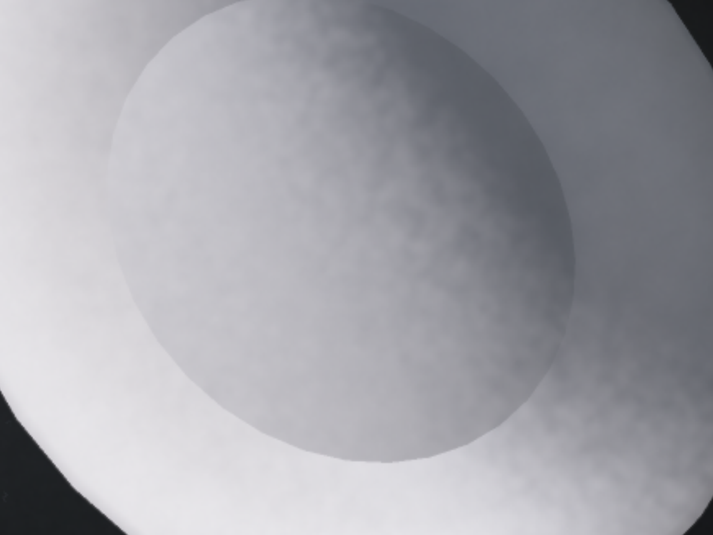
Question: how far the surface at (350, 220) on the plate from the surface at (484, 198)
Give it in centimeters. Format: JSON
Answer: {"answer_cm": 3.8}

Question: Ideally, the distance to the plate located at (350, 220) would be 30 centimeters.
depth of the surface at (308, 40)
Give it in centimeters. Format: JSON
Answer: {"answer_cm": 53.5}

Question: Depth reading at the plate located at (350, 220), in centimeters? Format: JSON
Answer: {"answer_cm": 52.1}

